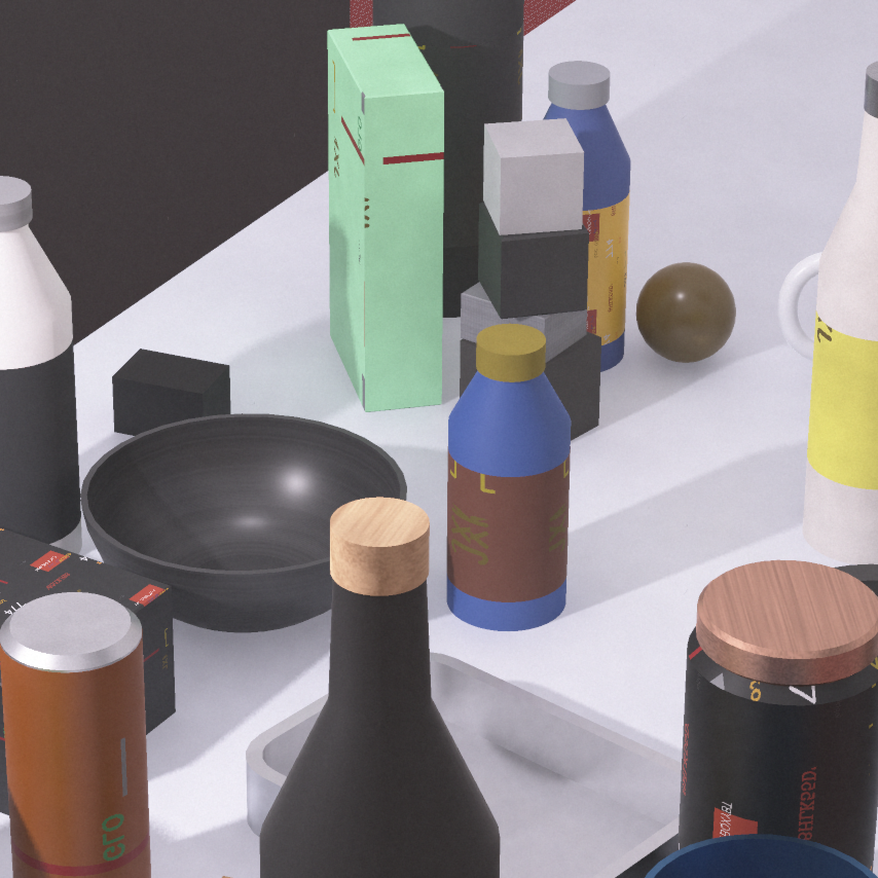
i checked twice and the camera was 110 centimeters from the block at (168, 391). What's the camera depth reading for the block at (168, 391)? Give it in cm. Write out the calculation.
Distance from the camera = 110.0 cm, as given
No estimate is needed, so the answer is 110.0 cm.
